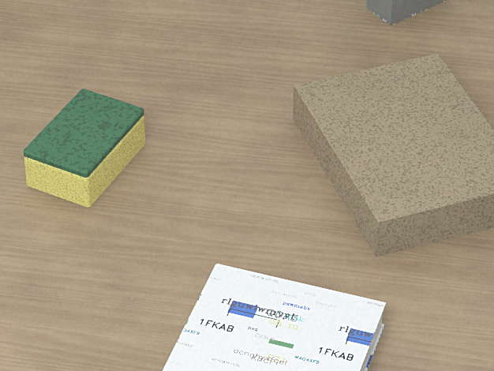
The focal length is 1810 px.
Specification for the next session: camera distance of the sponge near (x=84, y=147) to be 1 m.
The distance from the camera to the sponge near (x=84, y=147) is 1.3 m.
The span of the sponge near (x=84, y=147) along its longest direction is 0.1 m.
